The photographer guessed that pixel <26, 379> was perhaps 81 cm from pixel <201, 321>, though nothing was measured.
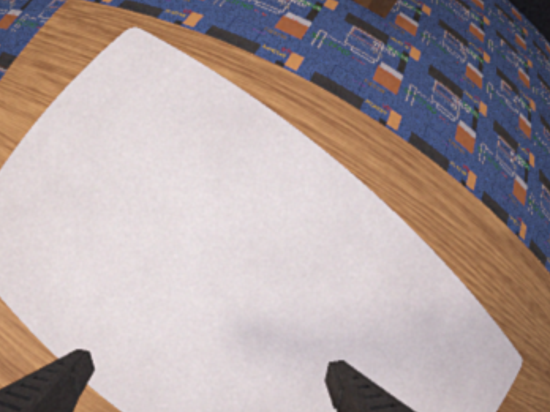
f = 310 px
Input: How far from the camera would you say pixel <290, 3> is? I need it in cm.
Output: Roughly 97 cm.
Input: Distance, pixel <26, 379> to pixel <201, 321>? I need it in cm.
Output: Roughly 10 cm.
